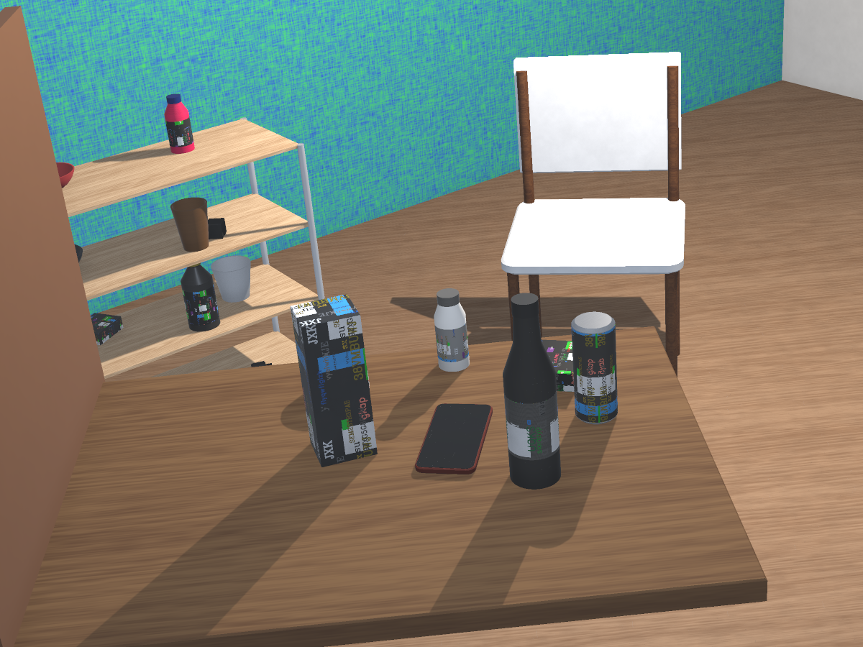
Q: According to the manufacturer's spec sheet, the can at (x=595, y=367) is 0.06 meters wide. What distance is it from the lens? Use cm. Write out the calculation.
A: Physical span = 6.0 cm, as given
Opposite edges: (573, 368), (615, 367)
Span in the image = √((615 - 573)² + (368 - 367)²) = 42 px
Focal length ≈ 1350 px
Distance = focal length · physical span / span in the image = 1350 · 6.0 / 42 = 192.9 cm
